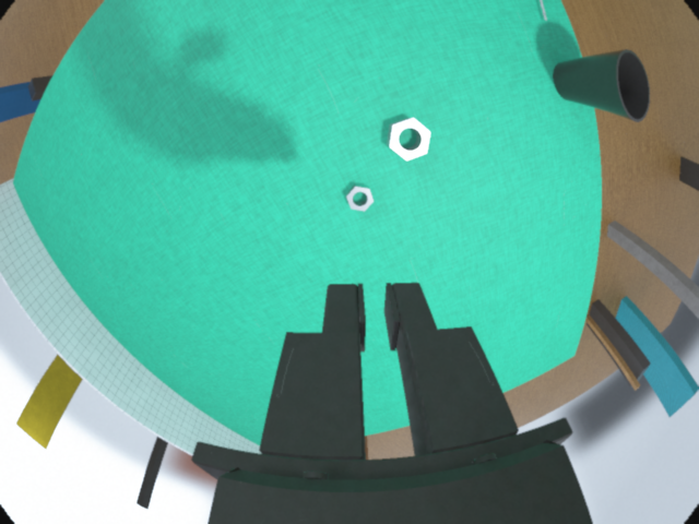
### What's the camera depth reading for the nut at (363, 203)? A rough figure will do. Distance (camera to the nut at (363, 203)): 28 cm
28 cm

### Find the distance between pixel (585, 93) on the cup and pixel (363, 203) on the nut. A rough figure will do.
29 cm

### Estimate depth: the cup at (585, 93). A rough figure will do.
16 cm

